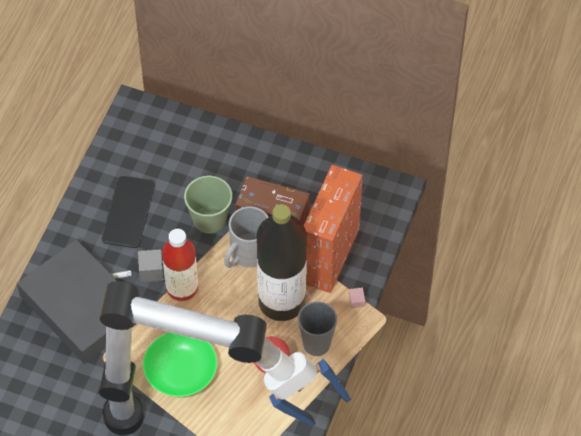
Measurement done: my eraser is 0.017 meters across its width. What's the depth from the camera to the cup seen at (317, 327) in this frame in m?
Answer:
3.4 meters.
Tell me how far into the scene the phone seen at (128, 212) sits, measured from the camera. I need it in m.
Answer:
3.6 meters.
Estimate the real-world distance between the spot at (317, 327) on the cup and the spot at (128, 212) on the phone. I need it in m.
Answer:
0.4 meters.
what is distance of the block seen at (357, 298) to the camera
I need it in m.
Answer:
3.5 meters.
